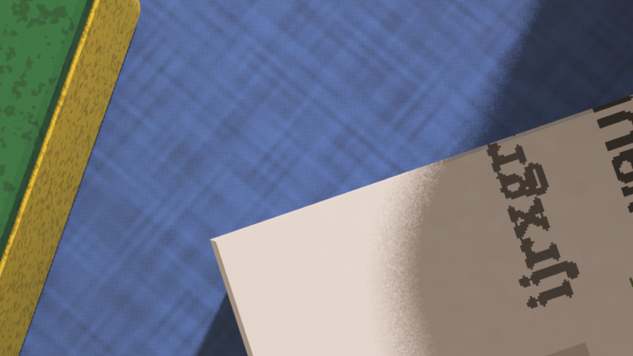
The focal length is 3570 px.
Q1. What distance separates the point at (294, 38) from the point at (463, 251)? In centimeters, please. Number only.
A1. 5.8

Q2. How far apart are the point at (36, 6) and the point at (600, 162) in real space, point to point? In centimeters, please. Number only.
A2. 8.7

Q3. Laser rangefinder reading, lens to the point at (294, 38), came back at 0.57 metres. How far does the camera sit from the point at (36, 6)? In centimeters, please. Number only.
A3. 53.7

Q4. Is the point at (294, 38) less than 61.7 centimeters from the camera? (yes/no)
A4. yes

